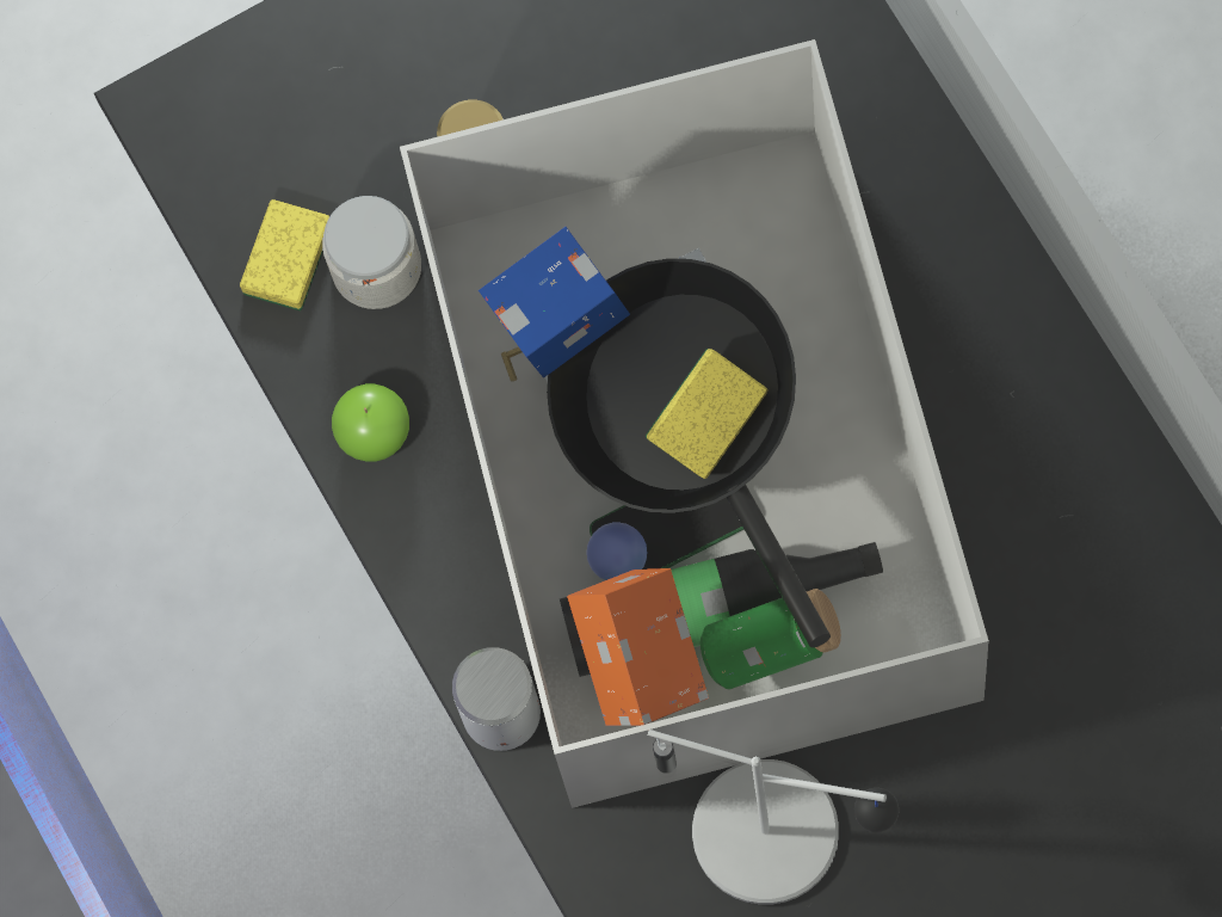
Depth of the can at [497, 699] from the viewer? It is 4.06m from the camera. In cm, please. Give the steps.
Distance from the camera ~ 406.0 cm (as stated)
There's nothing to calculate: the depth is 406.0 cm.
